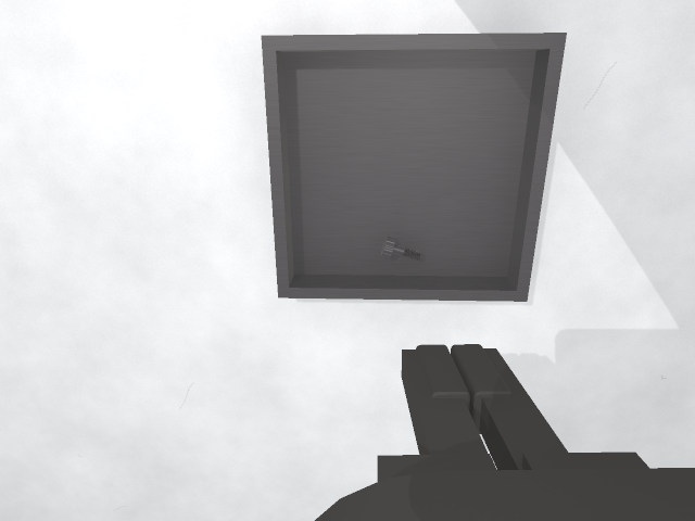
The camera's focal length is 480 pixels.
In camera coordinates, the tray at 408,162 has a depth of 0.26 m.
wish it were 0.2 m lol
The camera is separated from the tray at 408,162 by 0.26 m.
